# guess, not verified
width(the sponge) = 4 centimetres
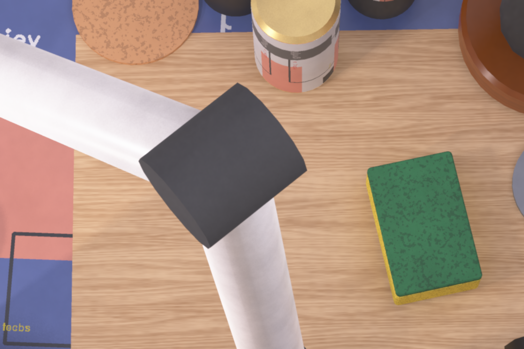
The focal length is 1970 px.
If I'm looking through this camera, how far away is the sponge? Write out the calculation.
Physical size: about 6.9 cm
Edges: (379, 238), (468, 217)
Size in pixels = sqrt((468 - 379)^2 + (238 - 217)^2) = 91 px
Depth = focal length * physical size / size in pixels = 1970 * 6.9 / 91 = 149.4 cm
